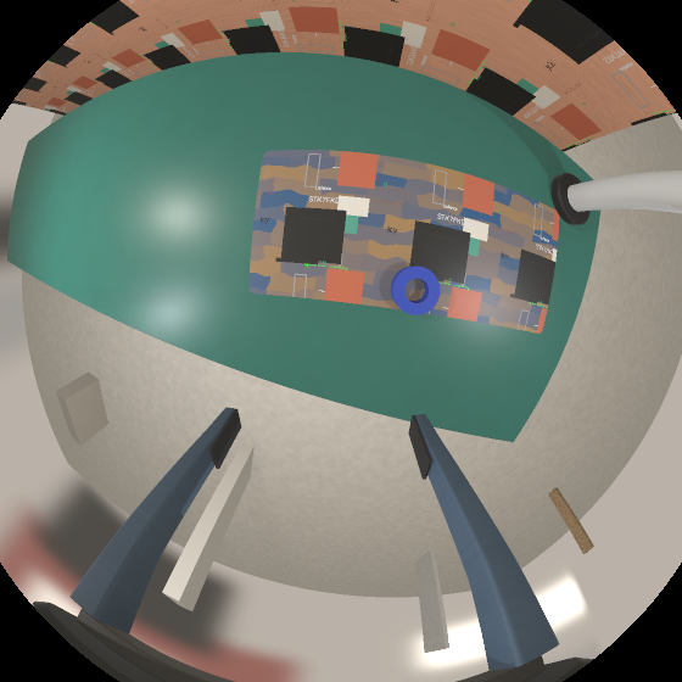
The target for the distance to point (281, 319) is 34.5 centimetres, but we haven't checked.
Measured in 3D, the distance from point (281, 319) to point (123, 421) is 252.4 centimetres.
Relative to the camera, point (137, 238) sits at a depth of 31.9 centimetres.
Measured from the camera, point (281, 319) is 35 centimetres away.
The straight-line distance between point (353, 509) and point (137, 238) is 216.1 centimetres.
